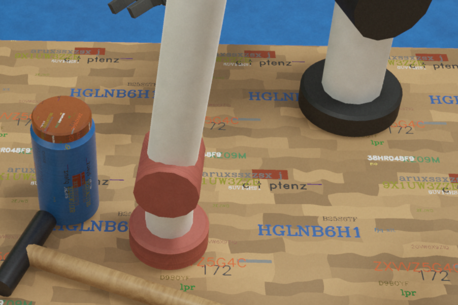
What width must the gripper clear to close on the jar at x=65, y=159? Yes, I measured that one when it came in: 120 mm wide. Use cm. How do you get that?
True span ~ 12.0 cm, as given
There's nothing to calculate: the width is 12.0 cm.
